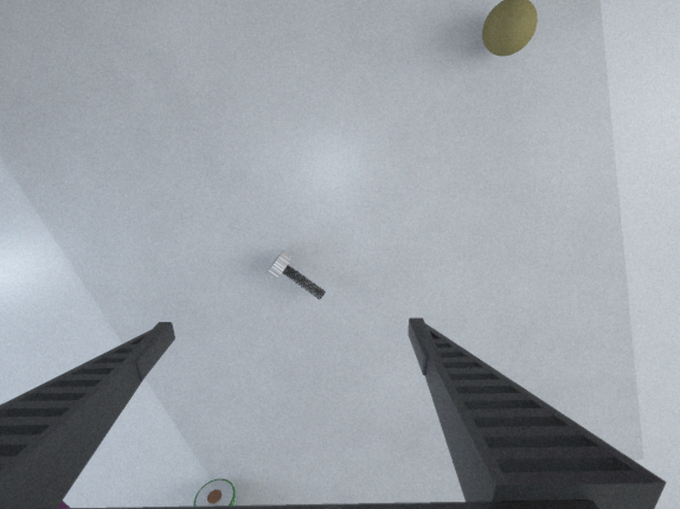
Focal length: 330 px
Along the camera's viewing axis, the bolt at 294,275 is 8.6 inches out.
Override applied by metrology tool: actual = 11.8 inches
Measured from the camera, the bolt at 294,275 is 11.8 inches away.
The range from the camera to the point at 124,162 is 11.2 inches.
